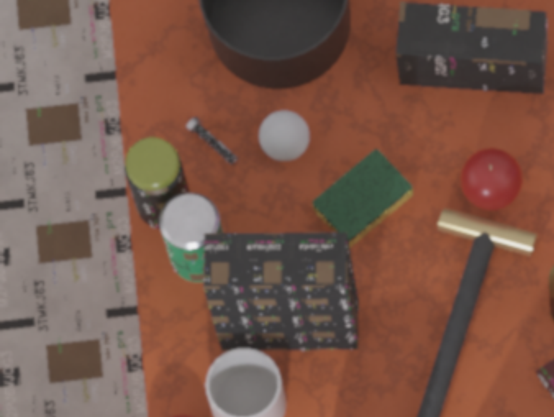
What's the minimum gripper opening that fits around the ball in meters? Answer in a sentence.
The true width of the ball is 0.06 m.
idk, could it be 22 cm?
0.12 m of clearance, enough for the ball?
yes
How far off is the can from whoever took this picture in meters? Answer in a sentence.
Along the camera's viewing axis, the can is 4.51 m out.
